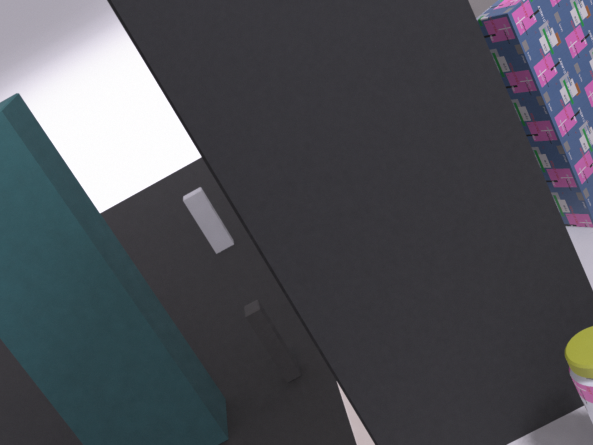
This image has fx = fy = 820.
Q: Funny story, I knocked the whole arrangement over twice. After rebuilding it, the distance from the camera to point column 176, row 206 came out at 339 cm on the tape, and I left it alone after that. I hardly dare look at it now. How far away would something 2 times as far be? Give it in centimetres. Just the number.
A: 678
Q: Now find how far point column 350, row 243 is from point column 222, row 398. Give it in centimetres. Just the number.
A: 141
